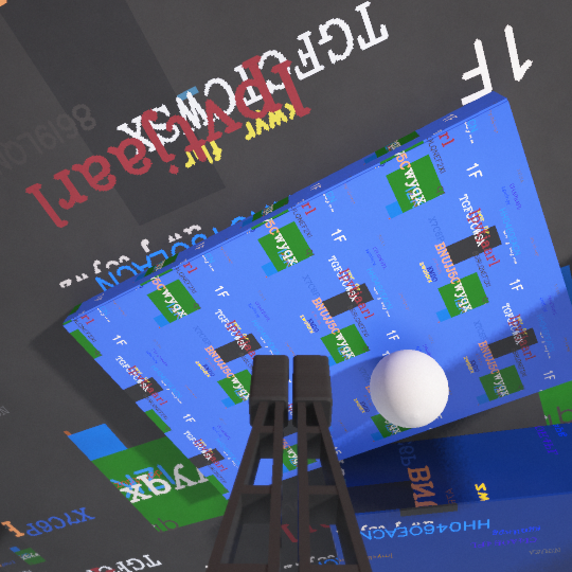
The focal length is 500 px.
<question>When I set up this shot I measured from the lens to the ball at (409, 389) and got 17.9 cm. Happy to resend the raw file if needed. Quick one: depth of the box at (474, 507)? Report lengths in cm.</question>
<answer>21.6</answer>
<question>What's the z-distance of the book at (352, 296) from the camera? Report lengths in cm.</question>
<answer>19</answer>
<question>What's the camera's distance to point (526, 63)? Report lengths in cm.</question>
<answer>15.9</answer>
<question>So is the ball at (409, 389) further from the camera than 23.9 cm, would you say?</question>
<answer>No</answer>
